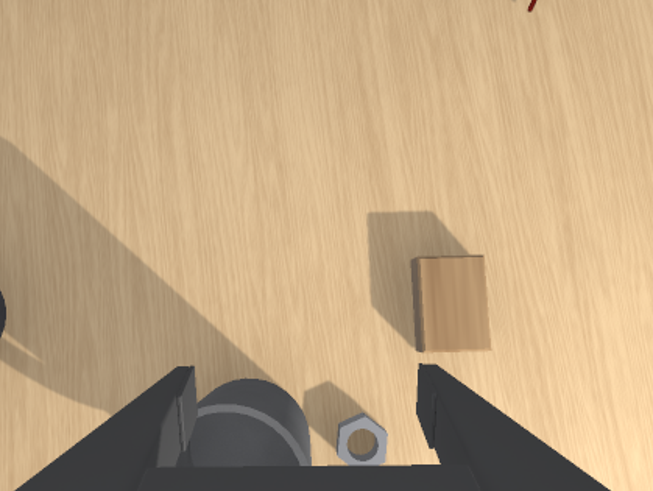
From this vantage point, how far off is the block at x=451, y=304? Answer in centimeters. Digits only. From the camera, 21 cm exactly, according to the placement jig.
21
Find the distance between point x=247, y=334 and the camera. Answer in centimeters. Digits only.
21.9
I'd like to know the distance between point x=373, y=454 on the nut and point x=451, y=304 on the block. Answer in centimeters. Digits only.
6.7
